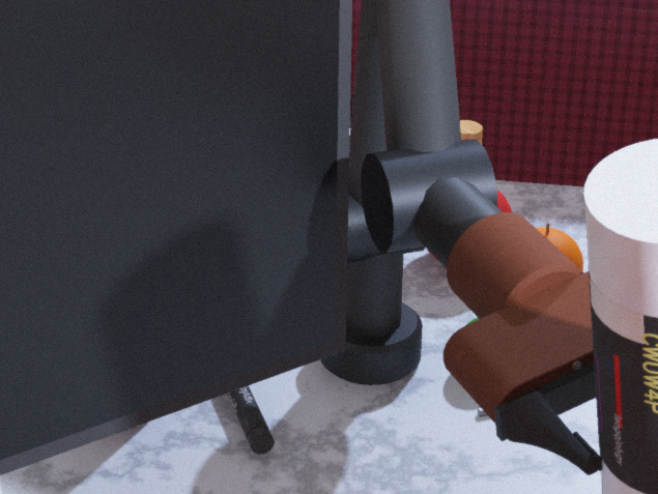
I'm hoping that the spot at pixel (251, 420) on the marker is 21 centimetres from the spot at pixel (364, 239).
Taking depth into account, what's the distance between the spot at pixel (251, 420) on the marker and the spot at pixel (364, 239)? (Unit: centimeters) 15.1
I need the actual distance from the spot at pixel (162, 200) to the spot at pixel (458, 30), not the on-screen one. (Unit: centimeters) 84.1
